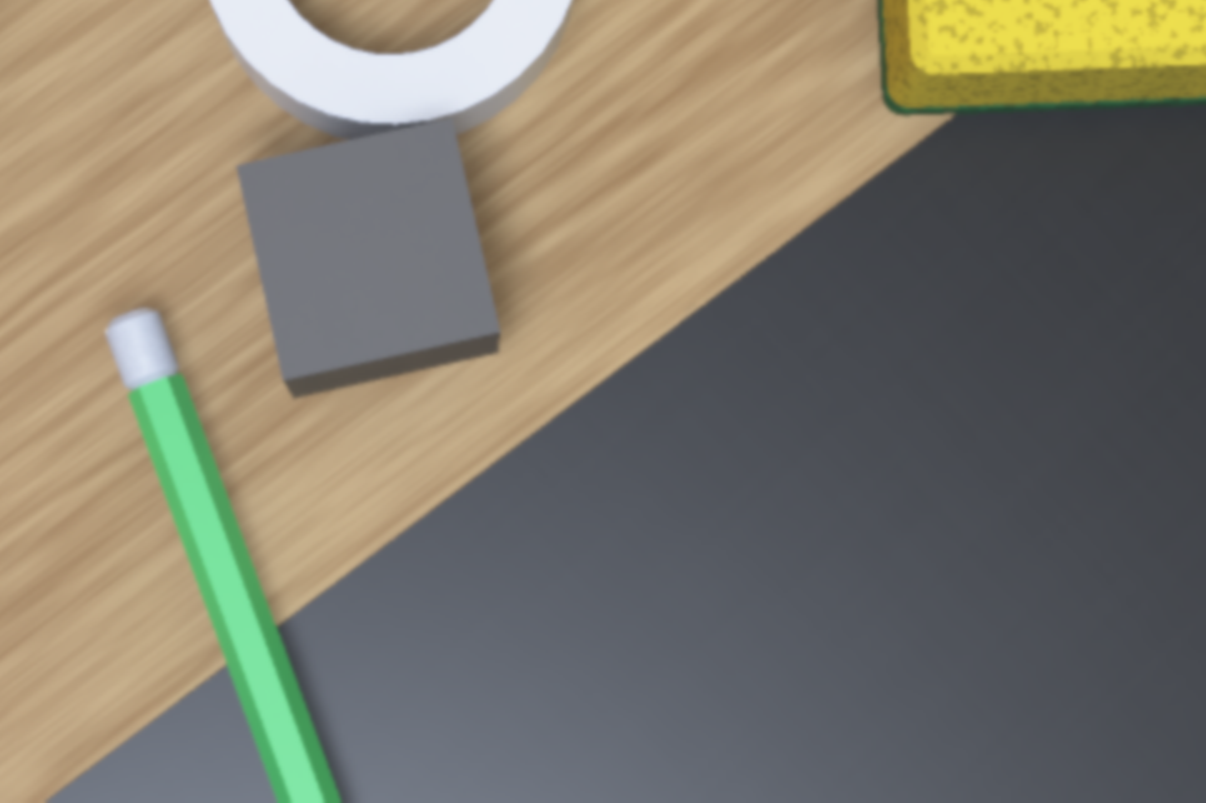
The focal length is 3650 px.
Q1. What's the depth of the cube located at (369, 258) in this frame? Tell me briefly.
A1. It's 458mm away.

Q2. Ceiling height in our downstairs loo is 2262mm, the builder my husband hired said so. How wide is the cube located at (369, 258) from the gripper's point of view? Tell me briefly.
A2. Approximately 27mm.

